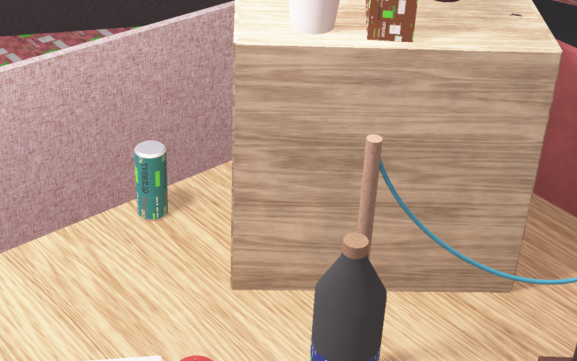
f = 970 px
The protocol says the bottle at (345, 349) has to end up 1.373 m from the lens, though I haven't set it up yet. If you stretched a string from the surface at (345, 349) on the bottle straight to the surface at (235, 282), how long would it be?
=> 0.385 m
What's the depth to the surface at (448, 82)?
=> 1.339 m
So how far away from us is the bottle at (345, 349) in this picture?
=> 1.174 m
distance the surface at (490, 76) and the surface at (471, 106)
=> 0.051 m
